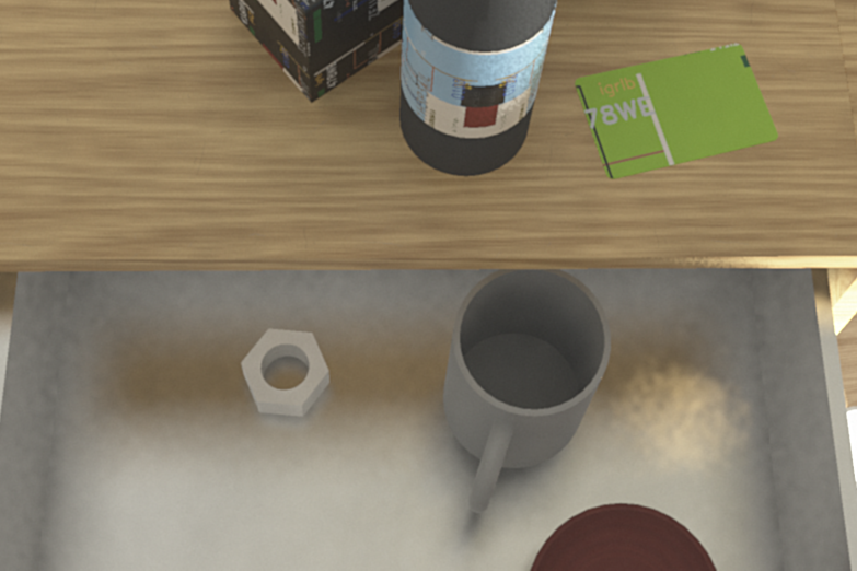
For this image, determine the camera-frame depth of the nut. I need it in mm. 765 millimetres.
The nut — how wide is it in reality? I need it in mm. 38 millimetres.
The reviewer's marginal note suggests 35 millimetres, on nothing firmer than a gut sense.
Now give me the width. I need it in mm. 38 millimetres.
